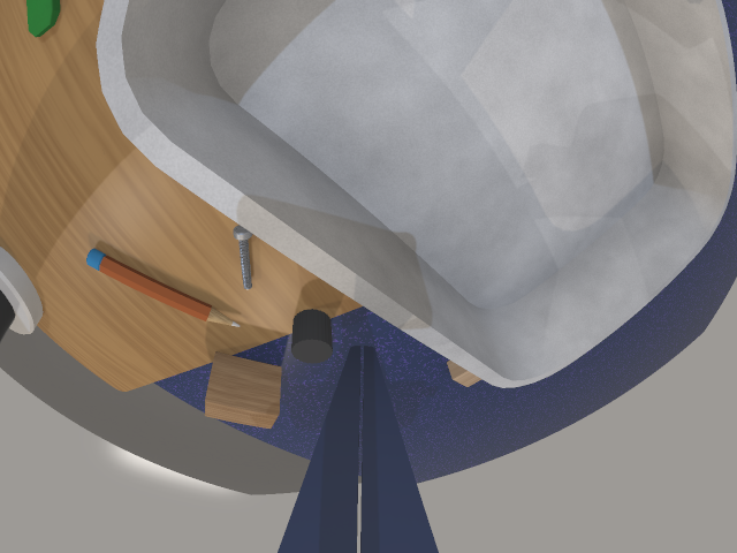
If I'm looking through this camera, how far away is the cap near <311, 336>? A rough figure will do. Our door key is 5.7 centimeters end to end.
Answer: Roughly 16 centimeters.
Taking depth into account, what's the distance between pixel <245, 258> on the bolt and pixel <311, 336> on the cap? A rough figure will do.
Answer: Roughly 6 centimeters.
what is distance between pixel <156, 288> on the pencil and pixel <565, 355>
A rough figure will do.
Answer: I get 25 centimeters.
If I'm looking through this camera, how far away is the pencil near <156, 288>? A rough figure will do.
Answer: Somewhere near 15 centimeters.
